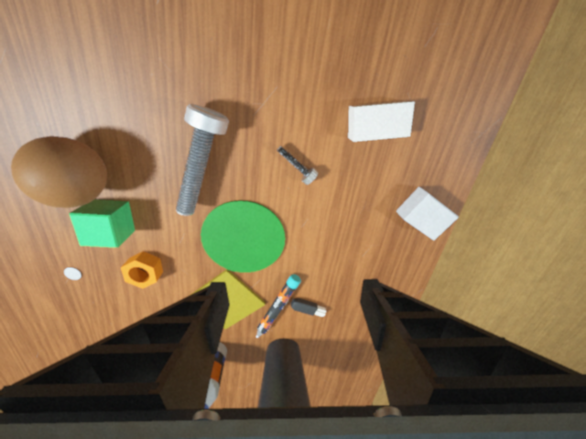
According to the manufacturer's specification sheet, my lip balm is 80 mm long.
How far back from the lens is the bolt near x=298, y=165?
~269 mm
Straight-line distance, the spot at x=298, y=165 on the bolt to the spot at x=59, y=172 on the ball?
~212 mm
